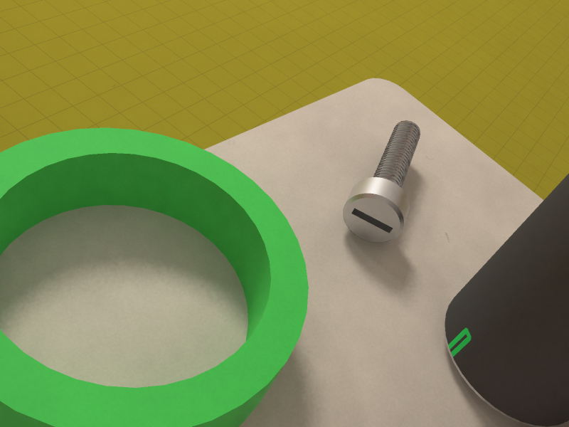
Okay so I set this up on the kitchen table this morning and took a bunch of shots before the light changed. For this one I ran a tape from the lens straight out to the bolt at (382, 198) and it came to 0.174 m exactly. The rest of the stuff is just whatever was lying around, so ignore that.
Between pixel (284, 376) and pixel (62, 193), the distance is 0.072 m.
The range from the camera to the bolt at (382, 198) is 0.174 m.
